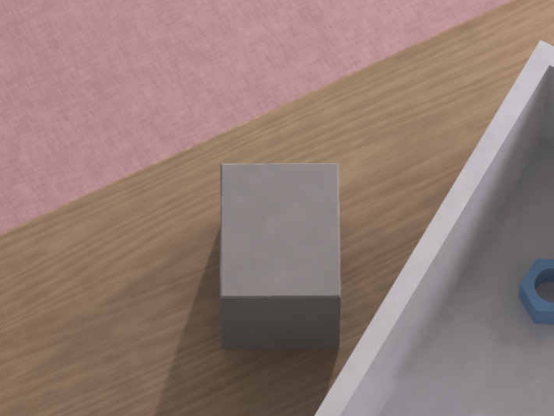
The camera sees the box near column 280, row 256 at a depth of 1.49m.
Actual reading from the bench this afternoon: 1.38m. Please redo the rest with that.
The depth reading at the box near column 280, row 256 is 1.38m.
